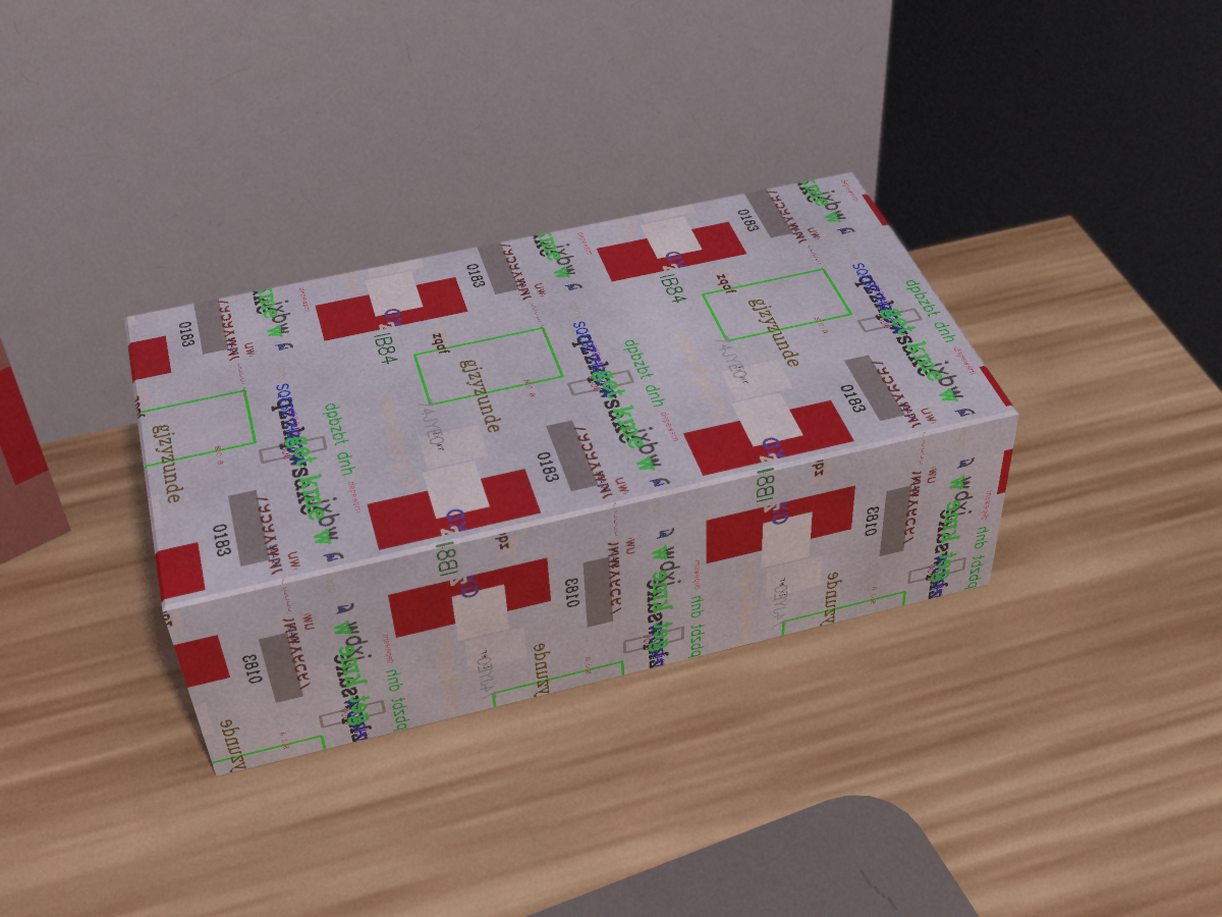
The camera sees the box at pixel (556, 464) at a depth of 36cm.
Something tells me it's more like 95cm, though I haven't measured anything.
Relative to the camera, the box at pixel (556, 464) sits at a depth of 36cm.
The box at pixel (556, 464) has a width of 11cm.
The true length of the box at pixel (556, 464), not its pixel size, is 18cm.
